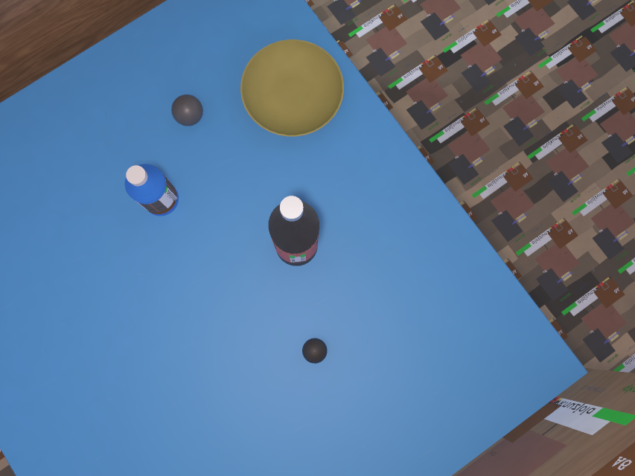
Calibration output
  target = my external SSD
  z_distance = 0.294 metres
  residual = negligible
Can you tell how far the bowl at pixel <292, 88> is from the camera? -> 1.082 metres
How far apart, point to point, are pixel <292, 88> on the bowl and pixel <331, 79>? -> 0.076 metres
